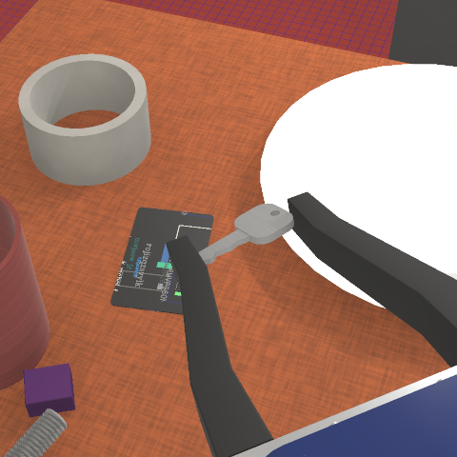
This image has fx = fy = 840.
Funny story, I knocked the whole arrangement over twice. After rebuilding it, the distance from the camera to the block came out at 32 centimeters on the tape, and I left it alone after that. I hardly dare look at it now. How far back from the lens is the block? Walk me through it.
Distance ≈ 32.0 cm (from the question)
So the depth is 32.0 cm.
